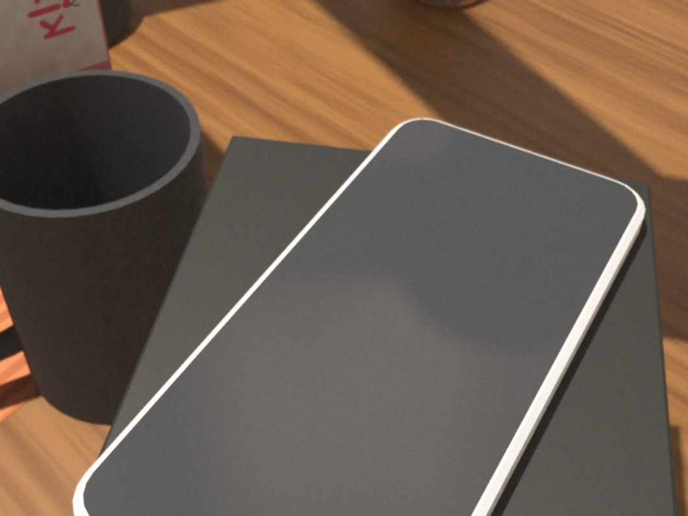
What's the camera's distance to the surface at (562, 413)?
The depth is 8 inches.

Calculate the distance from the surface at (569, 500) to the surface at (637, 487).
Roughly 0.6 inches in a straight line.

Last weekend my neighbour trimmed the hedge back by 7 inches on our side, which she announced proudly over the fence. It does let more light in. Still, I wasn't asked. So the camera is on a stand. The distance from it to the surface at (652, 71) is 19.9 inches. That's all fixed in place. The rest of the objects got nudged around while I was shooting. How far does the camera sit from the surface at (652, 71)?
The answer is 19.9 inches.

